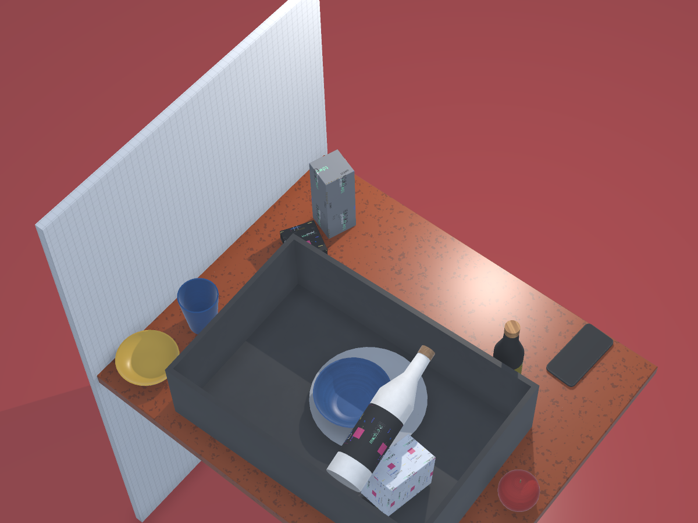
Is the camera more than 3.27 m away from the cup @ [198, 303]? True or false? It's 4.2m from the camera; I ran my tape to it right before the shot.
True.
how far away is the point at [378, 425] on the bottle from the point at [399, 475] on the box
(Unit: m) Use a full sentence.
Between the point at [399, 475] on the box and the point at [378, 425] on the bottle, the distance is 0.16 m.
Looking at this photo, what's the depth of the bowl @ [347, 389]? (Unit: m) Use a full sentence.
The bowl @ [347, 389] is at a depth of 4.07 m.
